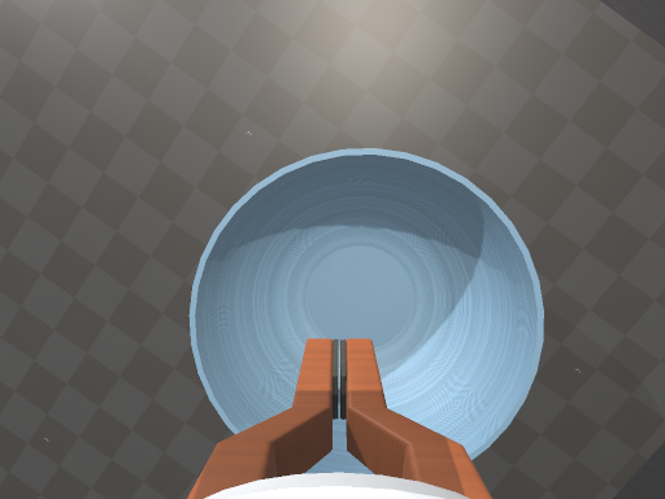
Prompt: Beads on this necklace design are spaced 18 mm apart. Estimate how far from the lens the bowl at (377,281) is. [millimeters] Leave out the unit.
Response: 243

